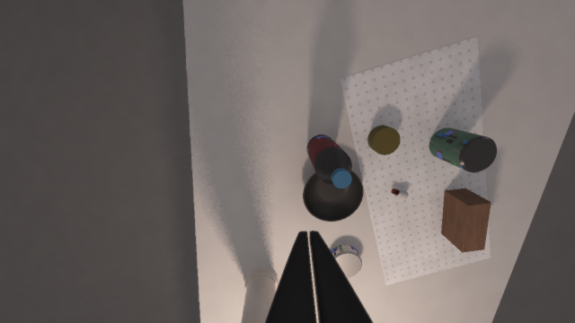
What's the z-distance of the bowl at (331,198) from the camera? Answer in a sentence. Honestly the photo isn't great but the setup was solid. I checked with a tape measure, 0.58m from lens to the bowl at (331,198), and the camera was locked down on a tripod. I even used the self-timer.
The camera is 0.58m from the bowl at (331,198).

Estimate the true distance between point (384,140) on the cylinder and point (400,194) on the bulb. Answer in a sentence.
It comes to 0.141m.

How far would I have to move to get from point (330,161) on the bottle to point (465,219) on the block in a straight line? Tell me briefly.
Straight line: 0.359m.

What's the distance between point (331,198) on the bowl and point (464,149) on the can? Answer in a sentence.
I get 0.275m.

